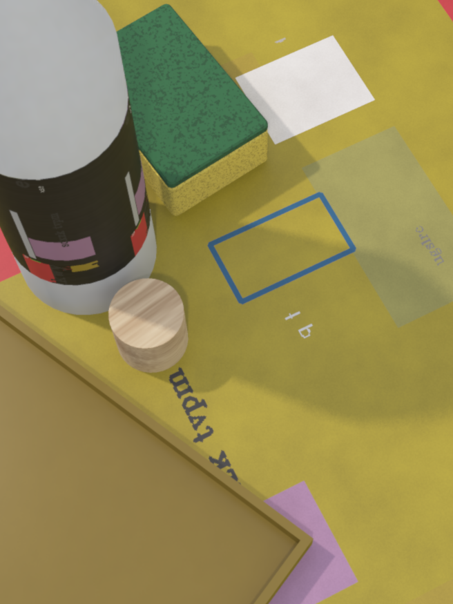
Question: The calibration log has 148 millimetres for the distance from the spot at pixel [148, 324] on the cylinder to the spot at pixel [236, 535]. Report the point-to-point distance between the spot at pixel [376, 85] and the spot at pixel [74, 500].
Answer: Approximately 386 millimetres.

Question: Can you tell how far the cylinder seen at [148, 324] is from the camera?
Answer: Approximately 743 millimetres.

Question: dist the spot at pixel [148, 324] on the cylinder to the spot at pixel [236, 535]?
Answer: 148 millimetres.

